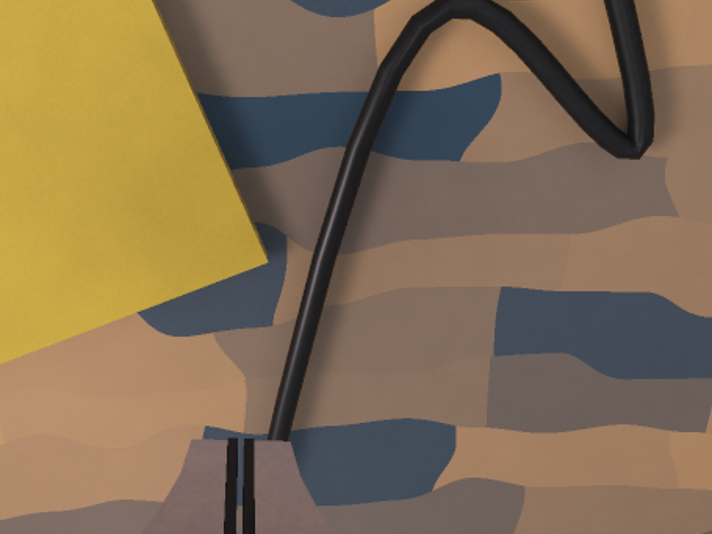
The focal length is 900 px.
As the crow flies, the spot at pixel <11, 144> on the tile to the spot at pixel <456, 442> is 13cm.
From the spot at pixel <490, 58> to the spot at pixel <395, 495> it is 11.4cm.
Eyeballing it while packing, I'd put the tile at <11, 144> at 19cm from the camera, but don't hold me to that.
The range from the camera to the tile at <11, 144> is 18cm.
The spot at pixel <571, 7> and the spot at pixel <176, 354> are 11.6cm apart.
